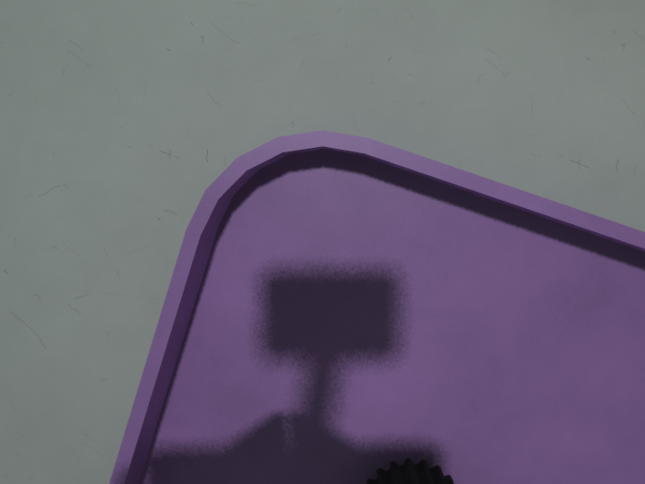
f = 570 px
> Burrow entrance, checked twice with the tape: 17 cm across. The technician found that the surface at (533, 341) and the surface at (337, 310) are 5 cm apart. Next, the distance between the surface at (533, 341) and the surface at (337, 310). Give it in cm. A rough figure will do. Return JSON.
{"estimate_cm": 5}
